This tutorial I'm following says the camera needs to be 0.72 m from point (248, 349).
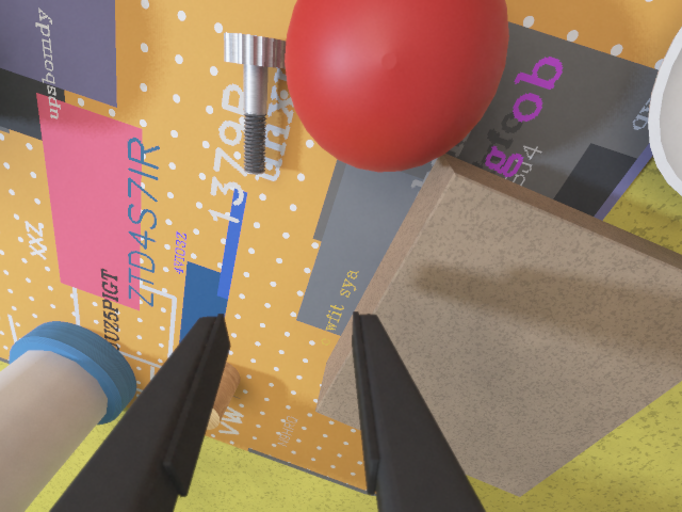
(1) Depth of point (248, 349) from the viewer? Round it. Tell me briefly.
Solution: Somewhere near 0.22 m.
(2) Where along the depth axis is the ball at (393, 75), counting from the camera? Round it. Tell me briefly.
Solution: 0.08 m from the camera.
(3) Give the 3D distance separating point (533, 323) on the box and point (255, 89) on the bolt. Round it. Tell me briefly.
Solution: Around 0.14 m, point to point.
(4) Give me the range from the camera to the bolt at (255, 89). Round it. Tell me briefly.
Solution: Close to 0.13 m.
